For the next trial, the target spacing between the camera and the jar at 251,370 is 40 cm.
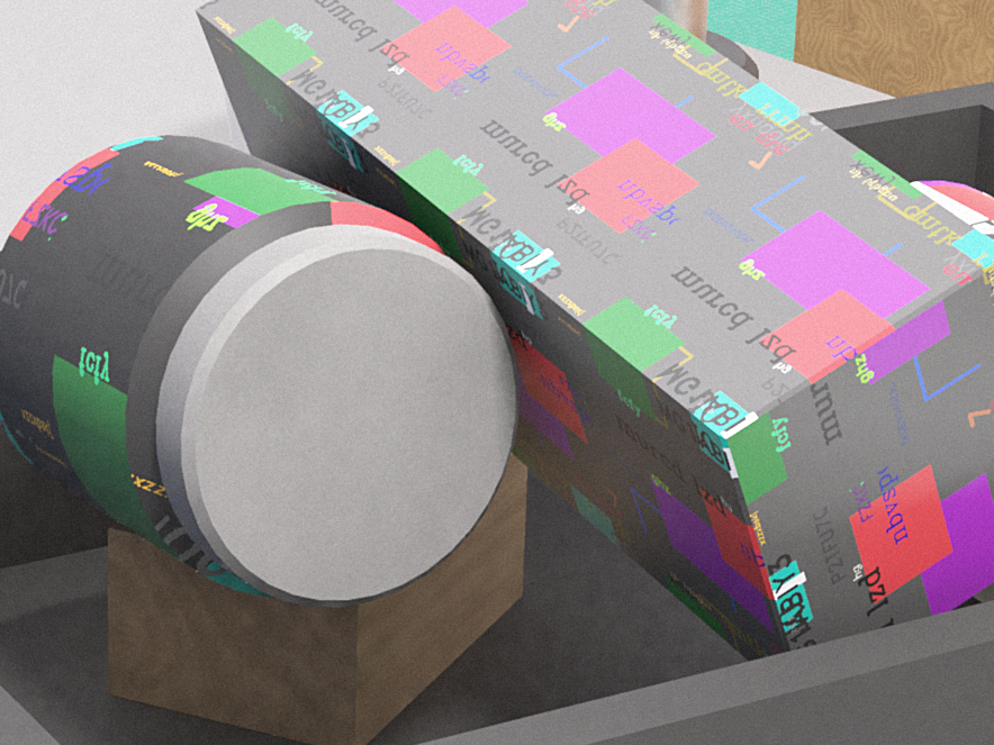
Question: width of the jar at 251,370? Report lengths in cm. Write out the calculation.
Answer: Depth ≈ 76.9 cm
Opposite edges: (160, 547), (338, 192)
Span in the image = √((338 - 160)² + (547 - 192)²) = 397 px
Focal length ≈ 3960 px
True span = depth · span in the image / focal length = 76.9 · 397 / 3960 = 7.7 cm
